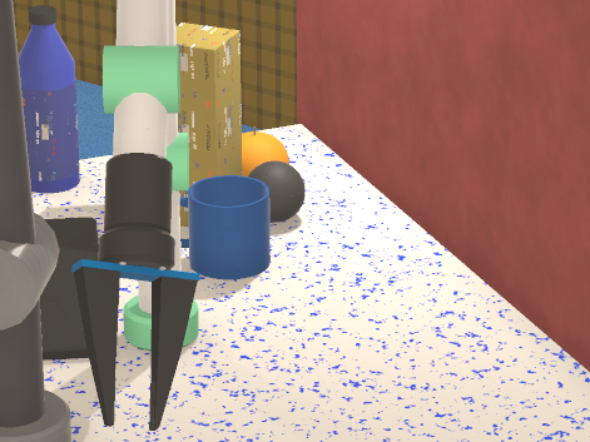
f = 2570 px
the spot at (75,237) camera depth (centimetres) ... 273
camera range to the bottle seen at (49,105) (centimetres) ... 283
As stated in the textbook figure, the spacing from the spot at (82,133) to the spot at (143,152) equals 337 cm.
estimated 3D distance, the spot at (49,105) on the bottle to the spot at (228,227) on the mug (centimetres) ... 31
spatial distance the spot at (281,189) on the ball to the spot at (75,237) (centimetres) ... 22
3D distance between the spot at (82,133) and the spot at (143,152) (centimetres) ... 337
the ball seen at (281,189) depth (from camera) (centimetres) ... 275
